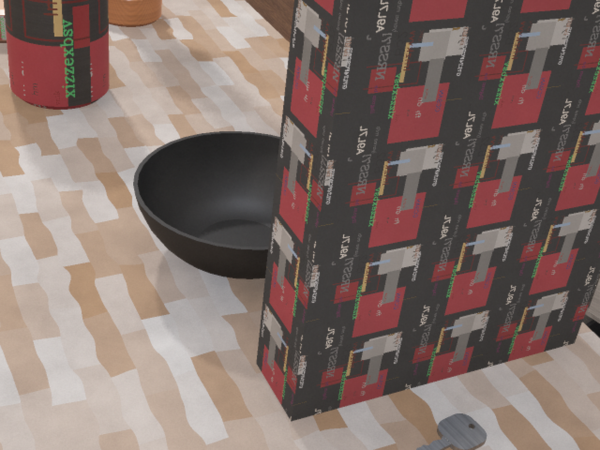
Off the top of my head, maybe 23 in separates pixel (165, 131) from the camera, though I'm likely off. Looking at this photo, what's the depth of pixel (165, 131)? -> That's 31.3 in.
